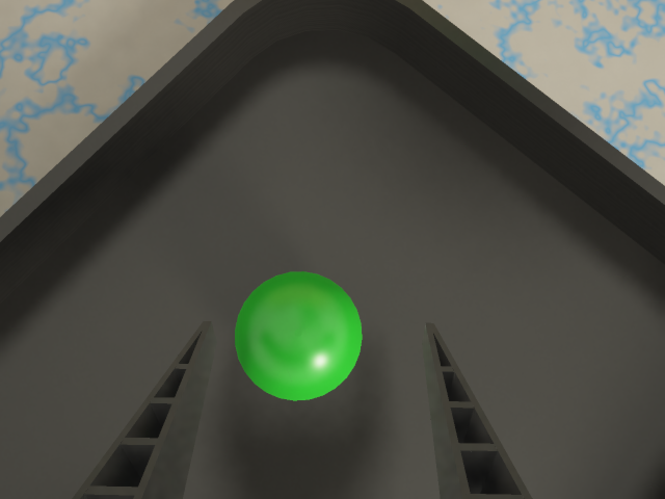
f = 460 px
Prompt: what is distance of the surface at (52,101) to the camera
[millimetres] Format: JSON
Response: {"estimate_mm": 227}

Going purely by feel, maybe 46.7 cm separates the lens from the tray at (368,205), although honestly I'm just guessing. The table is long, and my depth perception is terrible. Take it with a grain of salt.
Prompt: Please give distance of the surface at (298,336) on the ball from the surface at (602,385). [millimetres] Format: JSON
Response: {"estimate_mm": 148}

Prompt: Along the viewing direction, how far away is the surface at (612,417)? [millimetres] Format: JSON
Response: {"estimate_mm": 210}

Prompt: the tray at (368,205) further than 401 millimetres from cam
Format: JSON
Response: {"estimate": false}

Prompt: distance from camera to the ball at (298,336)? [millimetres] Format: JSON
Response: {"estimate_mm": 159}

